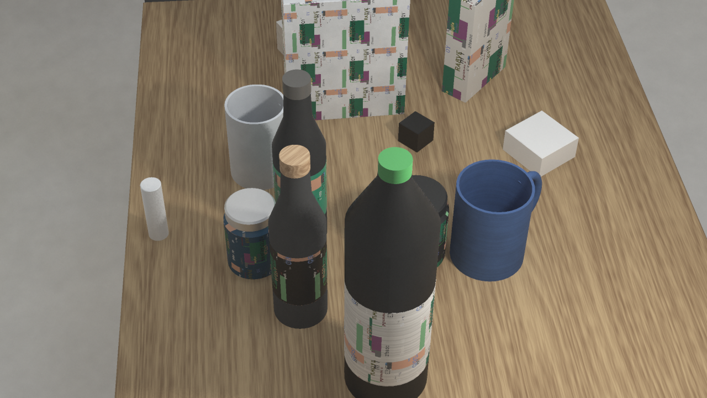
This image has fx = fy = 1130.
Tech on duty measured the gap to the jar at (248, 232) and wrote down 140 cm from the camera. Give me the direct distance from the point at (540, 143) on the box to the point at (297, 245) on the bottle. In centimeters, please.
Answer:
46.3 cm
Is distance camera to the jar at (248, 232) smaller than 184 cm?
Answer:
Yes
